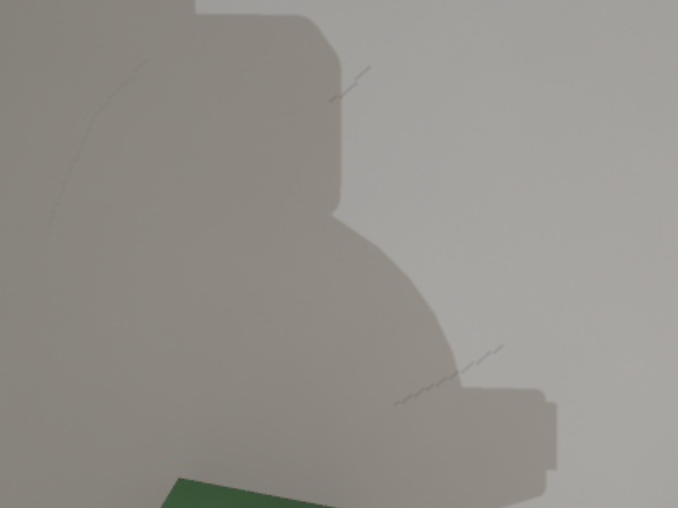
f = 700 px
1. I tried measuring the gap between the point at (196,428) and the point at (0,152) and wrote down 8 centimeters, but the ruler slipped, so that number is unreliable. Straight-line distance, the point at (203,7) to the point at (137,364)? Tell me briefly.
roughly 6.5 centimeters
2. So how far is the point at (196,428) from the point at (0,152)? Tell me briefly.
That's roughly 6 centimeters.
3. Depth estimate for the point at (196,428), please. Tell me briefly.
Roughly 12.6 centimeters from the viewpoint.
